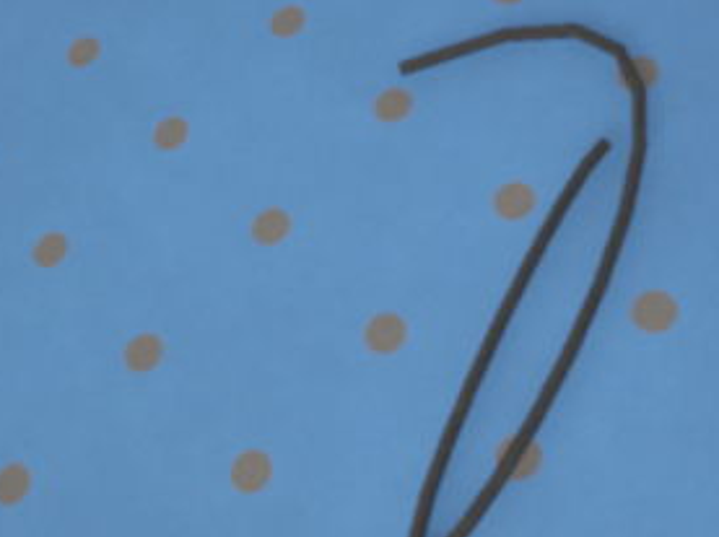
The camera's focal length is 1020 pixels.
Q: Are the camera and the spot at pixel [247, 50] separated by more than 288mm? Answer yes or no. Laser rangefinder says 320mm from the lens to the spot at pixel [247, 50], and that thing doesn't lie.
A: Yes.
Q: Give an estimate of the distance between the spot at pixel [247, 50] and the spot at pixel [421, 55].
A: 58mm.
